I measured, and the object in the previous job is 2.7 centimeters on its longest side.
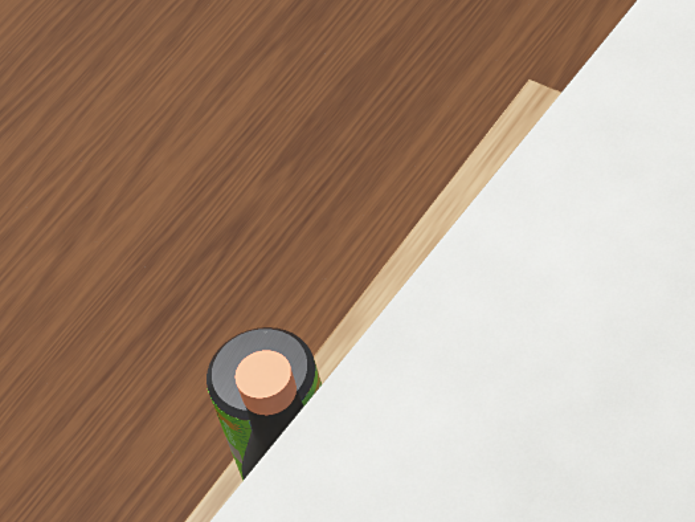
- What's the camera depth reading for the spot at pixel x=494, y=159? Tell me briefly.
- Around 146.5 centimeters.
